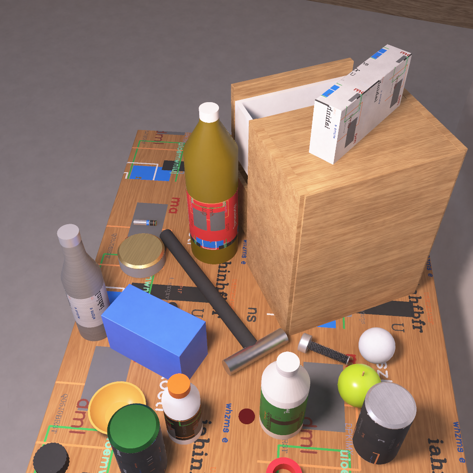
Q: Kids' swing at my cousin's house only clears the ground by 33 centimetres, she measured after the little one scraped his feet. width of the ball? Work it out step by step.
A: Distance from the camera: about 92.0 cm
Edges: (358, 345), (395, 345)
Apparent span = 395 - 358 = 37 px
Focal length: about 590 px
Physical span = distance from the camera * apparent span / focal length = 92.0 * 37 / 590 = 5.8 cm
